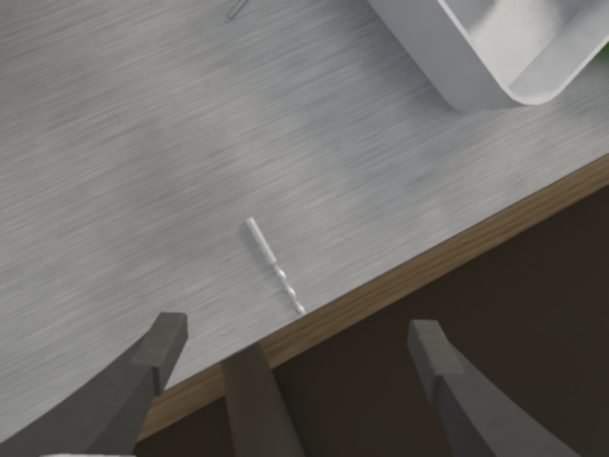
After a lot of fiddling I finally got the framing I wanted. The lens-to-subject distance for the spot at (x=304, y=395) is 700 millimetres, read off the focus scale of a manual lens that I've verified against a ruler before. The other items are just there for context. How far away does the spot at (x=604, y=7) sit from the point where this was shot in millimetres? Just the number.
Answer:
224
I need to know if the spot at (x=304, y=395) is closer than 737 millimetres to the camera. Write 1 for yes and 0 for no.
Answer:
1
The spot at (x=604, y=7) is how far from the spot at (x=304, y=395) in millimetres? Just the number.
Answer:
613
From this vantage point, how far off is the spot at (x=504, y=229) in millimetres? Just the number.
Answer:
887
